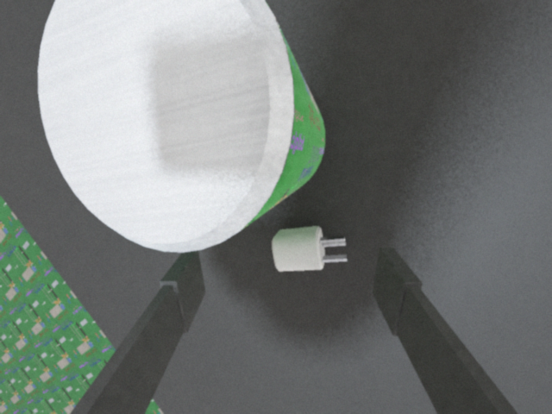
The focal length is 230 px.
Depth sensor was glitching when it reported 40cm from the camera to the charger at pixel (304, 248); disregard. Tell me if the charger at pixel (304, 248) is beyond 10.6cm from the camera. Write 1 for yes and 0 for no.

1

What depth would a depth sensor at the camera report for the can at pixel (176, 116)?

That's 5.2cm.

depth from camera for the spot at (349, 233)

Its depth is about 15.6cm.

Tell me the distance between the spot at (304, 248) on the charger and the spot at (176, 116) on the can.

Just about 10.6cm.

